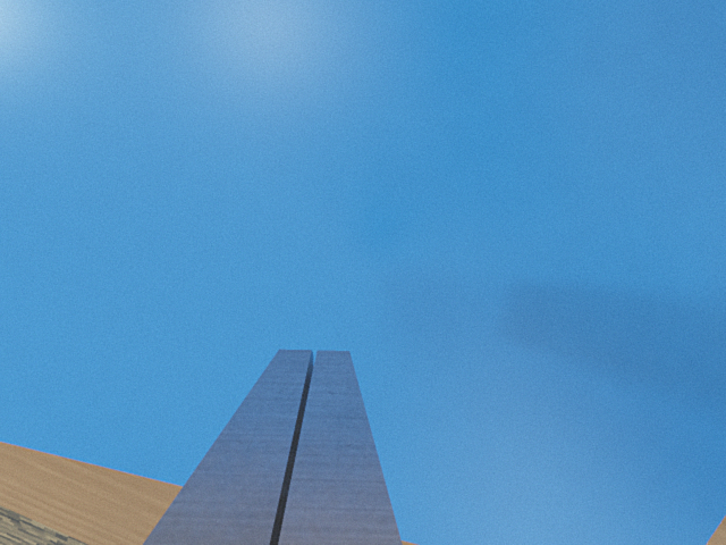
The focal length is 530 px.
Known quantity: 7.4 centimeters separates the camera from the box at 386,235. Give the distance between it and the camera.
7.4 centimeters

